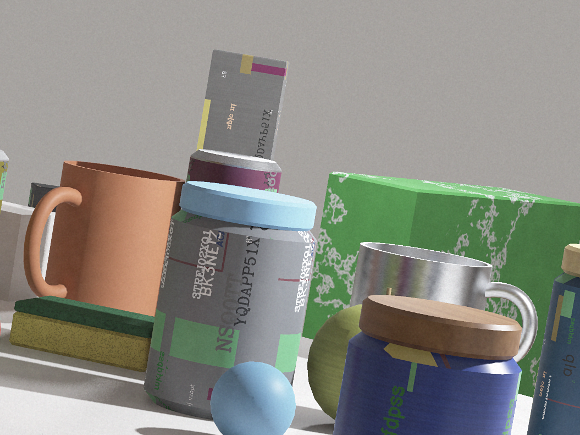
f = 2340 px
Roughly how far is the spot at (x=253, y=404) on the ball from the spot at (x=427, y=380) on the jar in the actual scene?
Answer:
Approximately 19.4 cm.
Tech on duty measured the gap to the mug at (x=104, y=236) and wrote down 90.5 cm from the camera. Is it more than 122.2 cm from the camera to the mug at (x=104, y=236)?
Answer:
No
